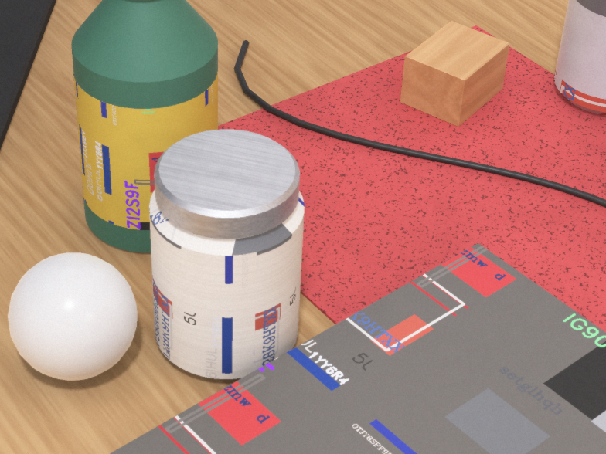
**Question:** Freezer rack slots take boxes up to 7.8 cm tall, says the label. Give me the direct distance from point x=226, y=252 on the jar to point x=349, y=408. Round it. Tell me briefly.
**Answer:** Around 9 cm.

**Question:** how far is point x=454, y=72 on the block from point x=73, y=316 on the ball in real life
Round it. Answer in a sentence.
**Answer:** I'd say 29 cm.

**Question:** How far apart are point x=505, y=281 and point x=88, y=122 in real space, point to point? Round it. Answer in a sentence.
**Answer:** The distance is about 21 cm.

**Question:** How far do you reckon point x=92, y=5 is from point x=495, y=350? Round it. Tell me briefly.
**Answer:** About 40 cm.

